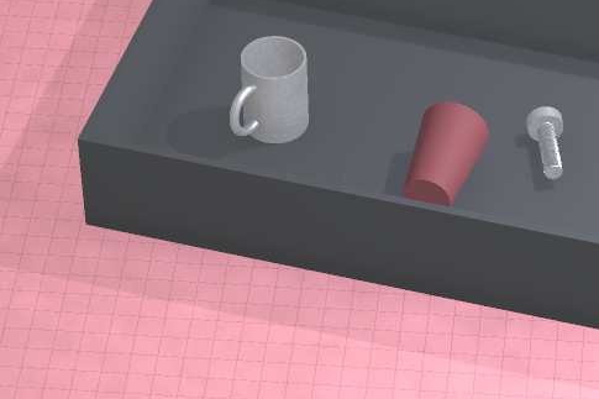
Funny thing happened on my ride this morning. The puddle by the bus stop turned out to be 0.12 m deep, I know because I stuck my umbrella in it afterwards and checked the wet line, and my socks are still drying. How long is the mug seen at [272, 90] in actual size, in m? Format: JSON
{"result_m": 0.11}
